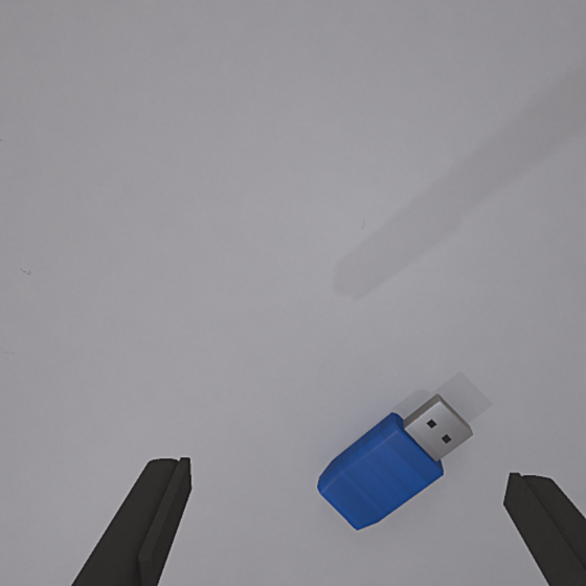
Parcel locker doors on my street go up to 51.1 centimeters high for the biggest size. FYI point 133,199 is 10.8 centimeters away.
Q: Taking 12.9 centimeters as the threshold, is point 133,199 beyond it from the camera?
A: no
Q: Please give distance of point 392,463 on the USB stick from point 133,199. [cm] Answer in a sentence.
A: It comes to 8.8 centimeters.
